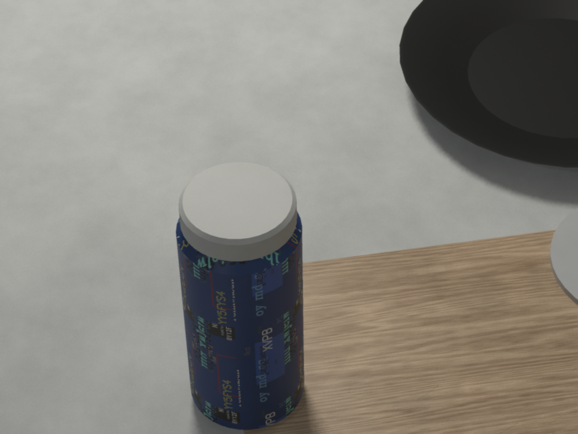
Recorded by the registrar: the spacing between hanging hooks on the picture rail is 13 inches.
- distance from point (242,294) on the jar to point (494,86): 13 inches
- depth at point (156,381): 33 inches
